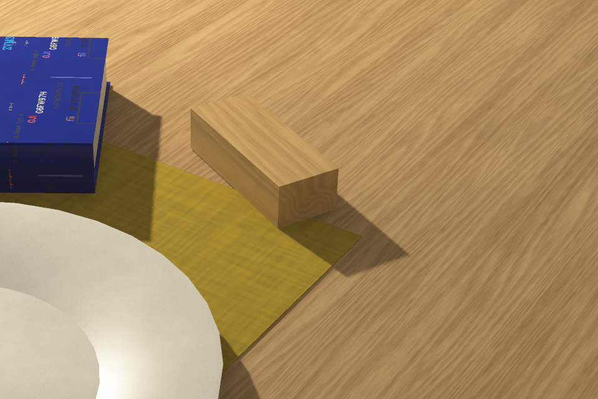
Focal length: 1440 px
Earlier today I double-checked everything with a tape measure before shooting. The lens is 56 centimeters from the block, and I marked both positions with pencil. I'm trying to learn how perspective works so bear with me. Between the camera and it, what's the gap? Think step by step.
Depth ≈ 56.0 cm (given)
No estimate is needed, so the answer is 56.0 cm.
